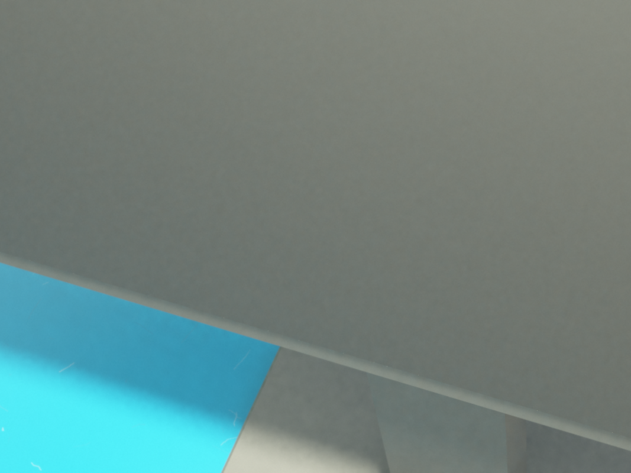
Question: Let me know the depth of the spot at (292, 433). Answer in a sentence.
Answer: The spot at (292, 433) sits about 60 cm away.

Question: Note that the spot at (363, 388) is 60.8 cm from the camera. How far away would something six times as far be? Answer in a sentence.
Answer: That would be 364.8 cm.

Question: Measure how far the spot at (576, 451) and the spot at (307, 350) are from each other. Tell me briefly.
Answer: Straight line: 17.7 cm.

